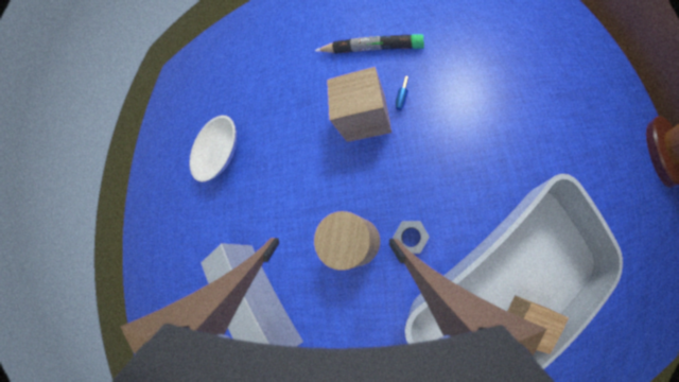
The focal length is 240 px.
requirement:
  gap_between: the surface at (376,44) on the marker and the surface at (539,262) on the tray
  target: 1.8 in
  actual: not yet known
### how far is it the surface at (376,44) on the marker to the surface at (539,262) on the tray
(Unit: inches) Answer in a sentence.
As the crow flies, the surface at (376,44) on the marker to the surface at (539,262) on the tray is 11 in.

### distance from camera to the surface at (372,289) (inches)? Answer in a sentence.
The camera sees the surface at (372,289) at a depth of 7.6 in.

